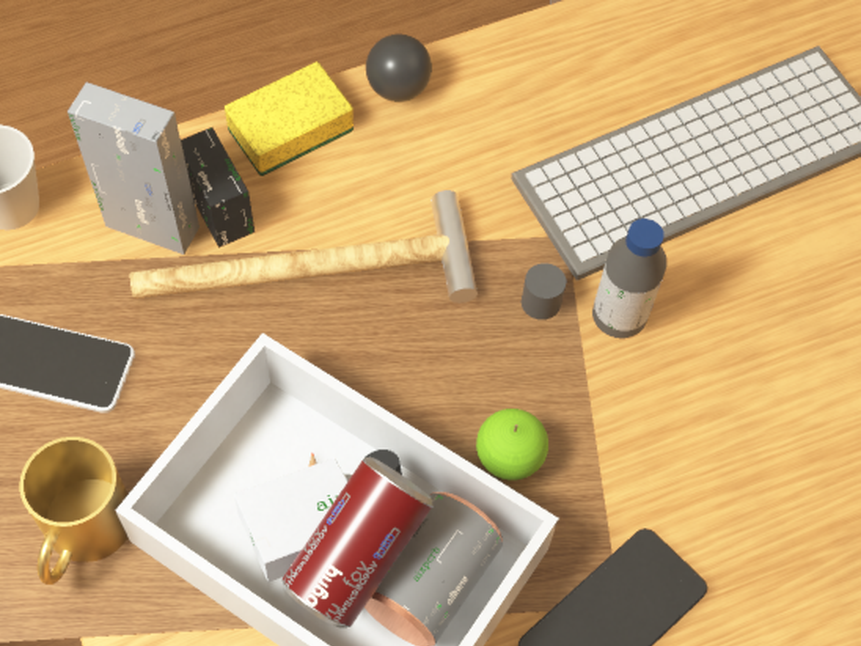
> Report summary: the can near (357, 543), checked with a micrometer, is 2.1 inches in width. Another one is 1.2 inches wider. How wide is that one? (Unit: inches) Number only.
3.3
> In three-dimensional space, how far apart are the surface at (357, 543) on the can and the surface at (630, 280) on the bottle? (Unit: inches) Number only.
11.3
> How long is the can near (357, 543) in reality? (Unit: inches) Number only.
4.1
